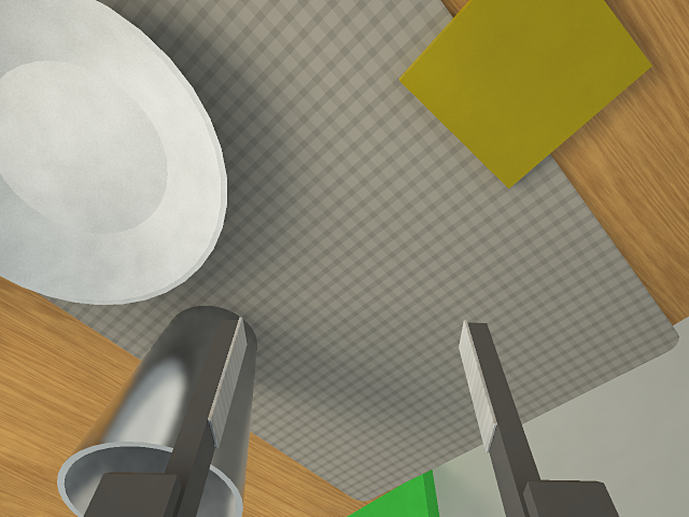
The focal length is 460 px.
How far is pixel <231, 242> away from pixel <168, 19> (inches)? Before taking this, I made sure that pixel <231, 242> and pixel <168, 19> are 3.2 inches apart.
3.2
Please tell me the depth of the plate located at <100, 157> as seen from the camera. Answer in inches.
6.6
